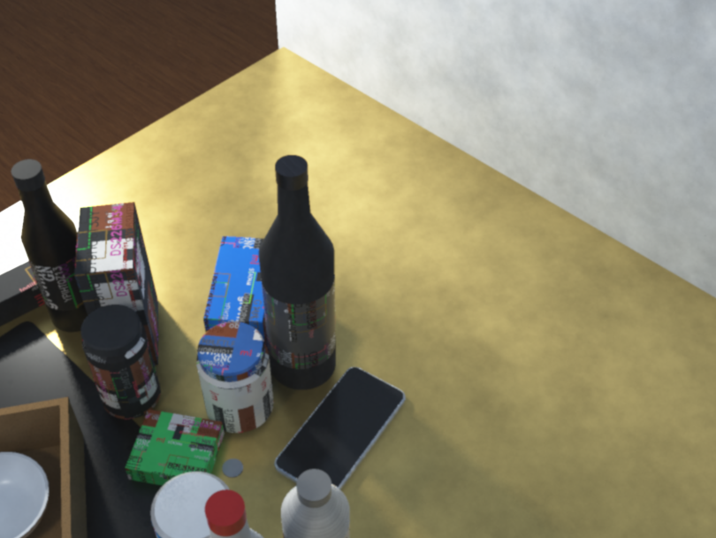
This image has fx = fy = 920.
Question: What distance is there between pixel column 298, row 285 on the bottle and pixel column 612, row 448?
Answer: about 383 millimetres

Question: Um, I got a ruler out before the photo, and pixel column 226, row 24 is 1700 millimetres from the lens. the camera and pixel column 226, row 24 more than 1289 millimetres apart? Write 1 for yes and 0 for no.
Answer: 1

